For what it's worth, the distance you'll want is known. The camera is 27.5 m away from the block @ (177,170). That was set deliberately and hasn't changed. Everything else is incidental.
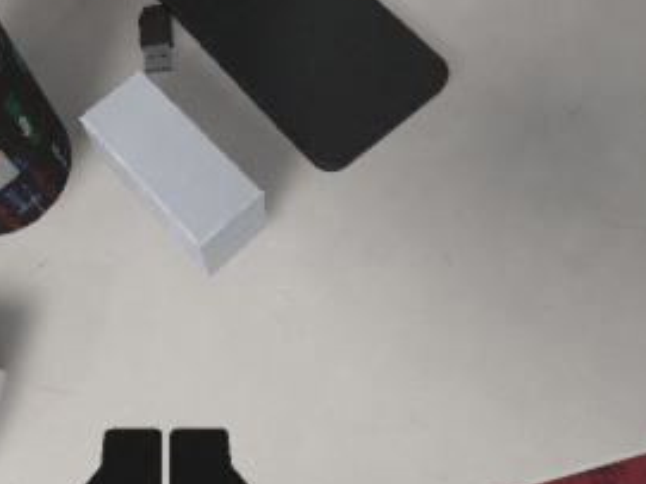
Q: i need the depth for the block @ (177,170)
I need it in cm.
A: Roughly 27.5 cm. The 27.5 m figure must have the wrong number or unit.
